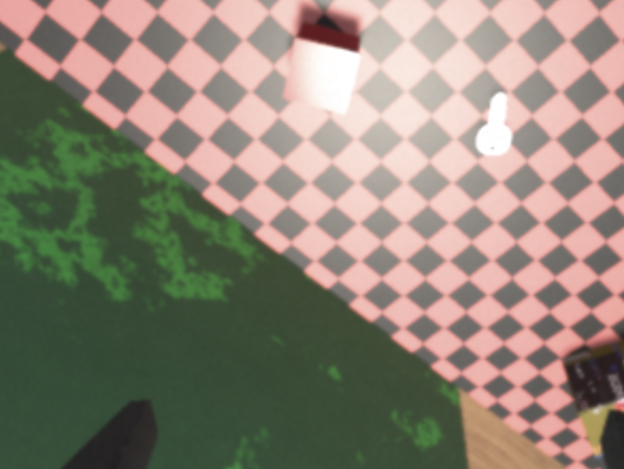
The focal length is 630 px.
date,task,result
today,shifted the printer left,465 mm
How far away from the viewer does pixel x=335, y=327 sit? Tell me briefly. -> Around 1076 mm.
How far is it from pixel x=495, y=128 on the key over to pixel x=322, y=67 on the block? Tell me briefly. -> Just about 110 mm.
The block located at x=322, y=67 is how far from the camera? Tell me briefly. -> Estimated at 319 mm.
